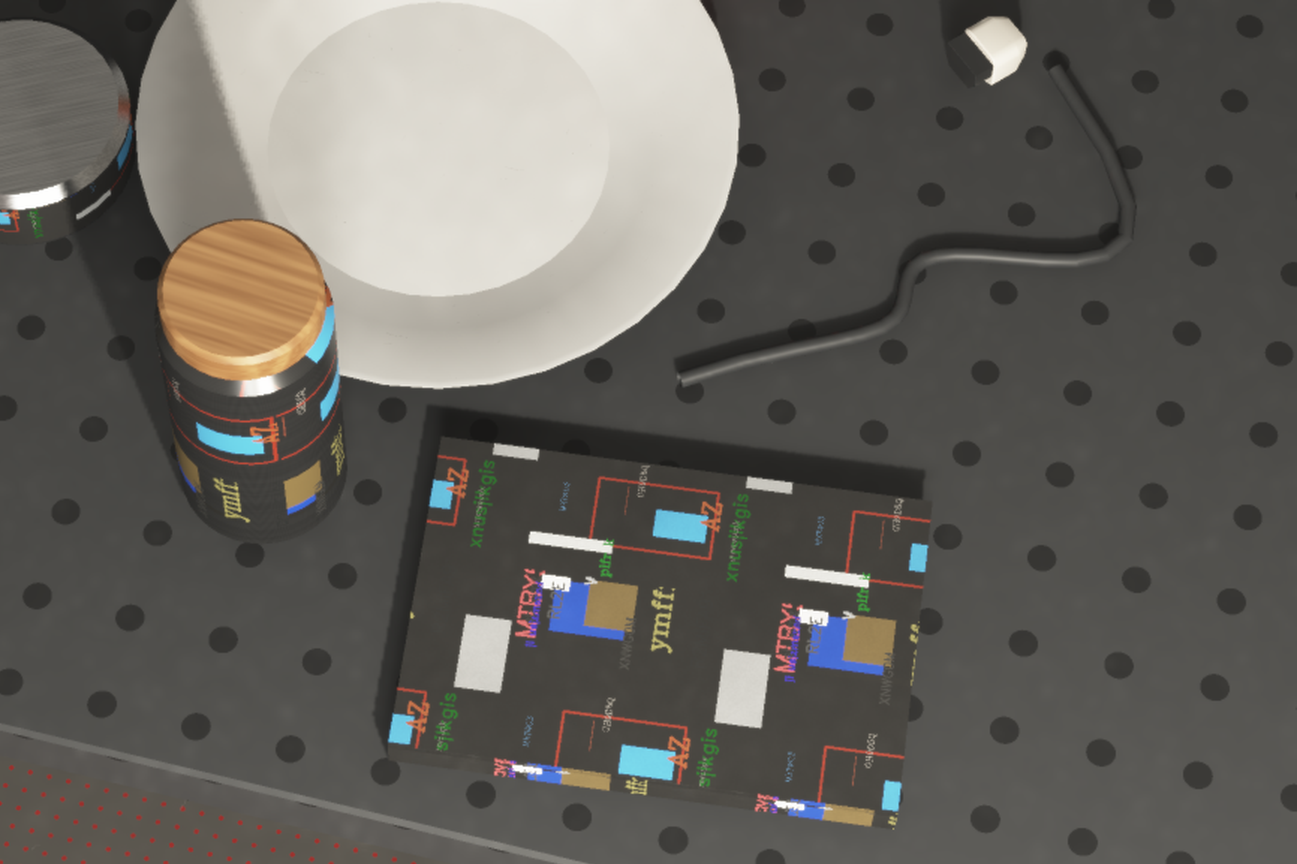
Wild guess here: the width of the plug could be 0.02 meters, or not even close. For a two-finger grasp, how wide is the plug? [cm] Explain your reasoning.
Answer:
Distance from the camera ≈ 148.3 cm
Edges: (955, 71), (1018, 33)
Apparent size = √((1018 - 955)² + (71 - 33)²) = 74 px
Focal length ≈ 3840 px
Real size = distance from the camera × apparent size / focal length = 148.3 × 74 / 3840 = 2.9 cm
